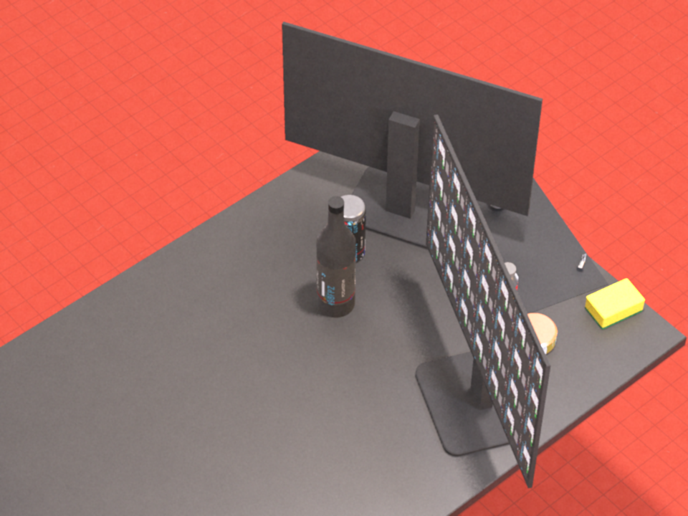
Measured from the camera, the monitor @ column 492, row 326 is 3.28 m away.
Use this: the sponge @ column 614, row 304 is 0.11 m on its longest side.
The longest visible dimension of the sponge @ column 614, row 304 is 0.11 m.
